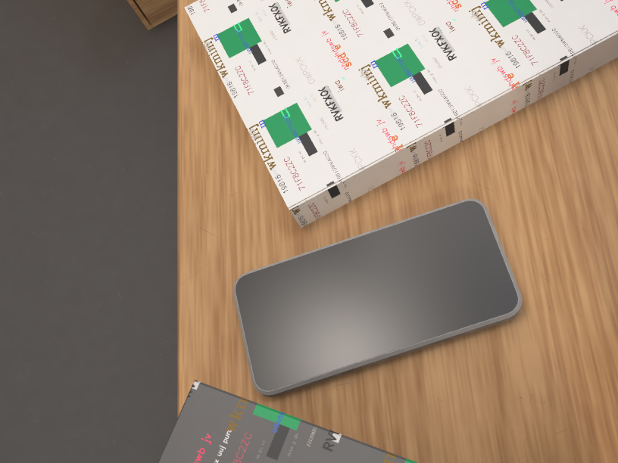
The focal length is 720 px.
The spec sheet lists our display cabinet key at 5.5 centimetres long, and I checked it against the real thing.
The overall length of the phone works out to 14.1 centimetres.
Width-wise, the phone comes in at 6.8 centimetres.
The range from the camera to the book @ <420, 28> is 40.3 centimetres.
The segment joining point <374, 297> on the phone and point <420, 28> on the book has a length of 15.5 centimetres.
